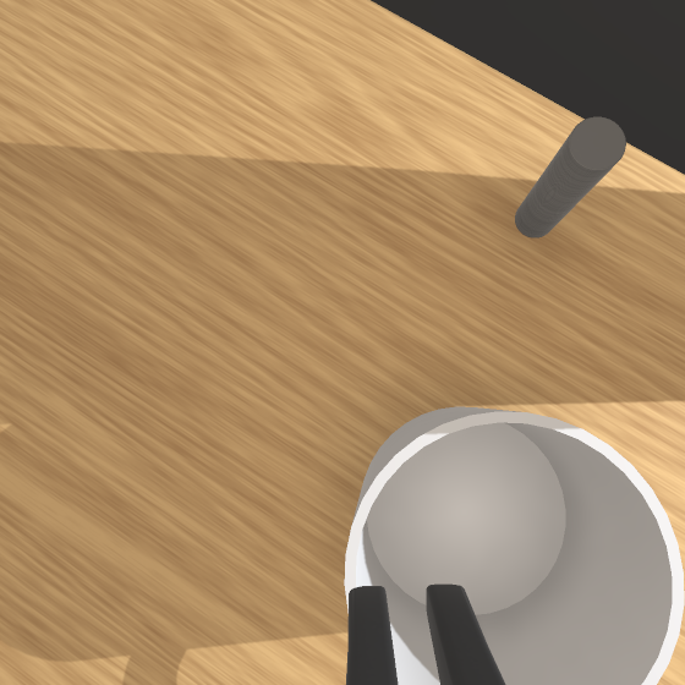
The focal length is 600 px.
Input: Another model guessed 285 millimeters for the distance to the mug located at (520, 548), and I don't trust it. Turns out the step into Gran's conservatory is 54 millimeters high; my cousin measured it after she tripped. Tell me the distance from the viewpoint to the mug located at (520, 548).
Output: I'd say 248 millimeters.
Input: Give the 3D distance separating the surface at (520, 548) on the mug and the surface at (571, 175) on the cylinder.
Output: About 148 millimeters apart.
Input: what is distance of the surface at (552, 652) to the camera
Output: The depth is 197 millimeters.
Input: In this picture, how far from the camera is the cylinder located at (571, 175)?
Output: Around 194 millimeters.
